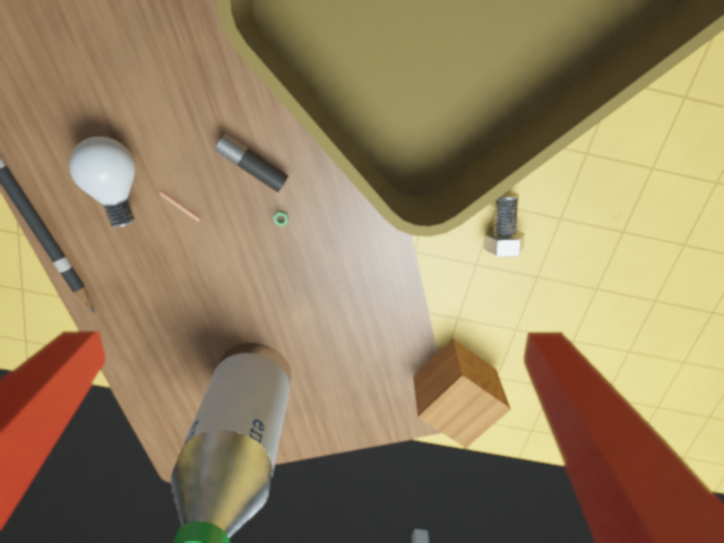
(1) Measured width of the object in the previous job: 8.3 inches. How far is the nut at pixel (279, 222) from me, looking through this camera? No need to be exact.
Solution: 15 inches
